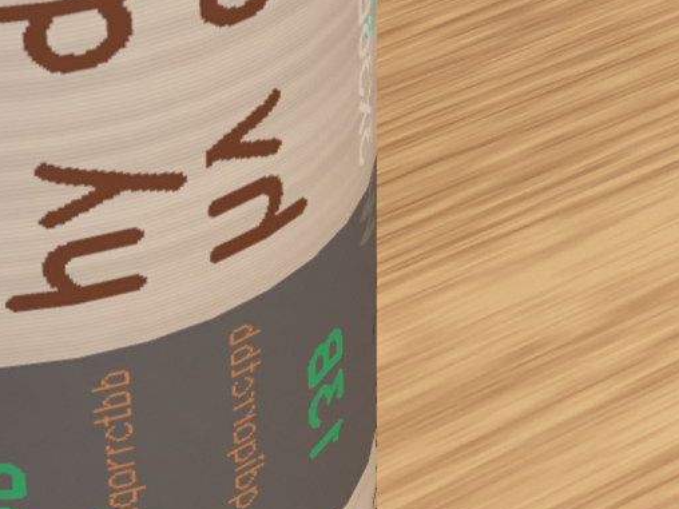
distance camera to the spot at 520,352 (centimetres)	32.2
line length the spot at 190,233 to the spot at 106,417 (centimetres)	1.9
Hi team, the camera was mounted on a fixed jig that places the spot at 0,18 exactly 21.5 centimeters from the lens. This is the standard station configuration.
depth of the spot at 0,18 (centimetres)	21.5
